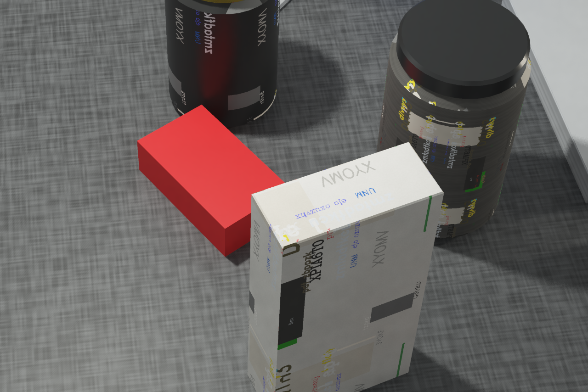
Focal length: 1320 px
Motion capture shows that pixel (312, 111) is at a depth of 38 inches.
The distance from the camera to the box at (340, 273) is 27.7 inches.
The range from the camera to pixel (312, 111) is 38 inches.
